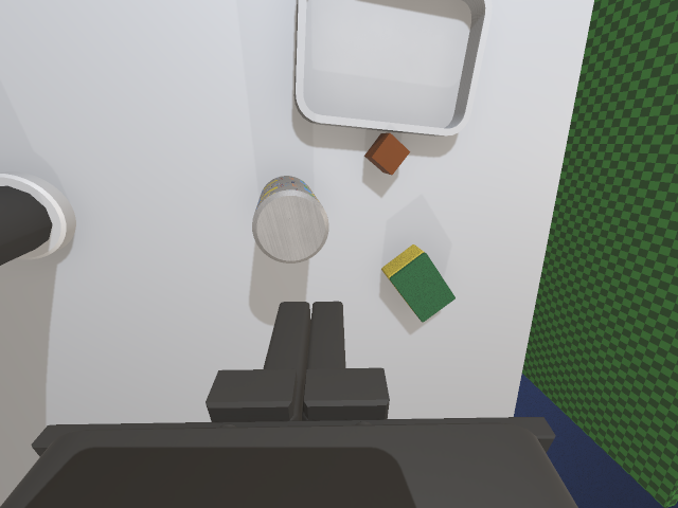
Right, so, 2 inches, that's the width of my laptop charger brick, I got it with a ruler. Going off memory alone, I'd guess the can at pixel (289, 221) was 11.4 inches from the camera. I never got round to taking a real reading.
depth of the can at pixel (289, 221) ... 10.1 inches
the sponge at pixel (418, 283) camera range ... 15.7 inches
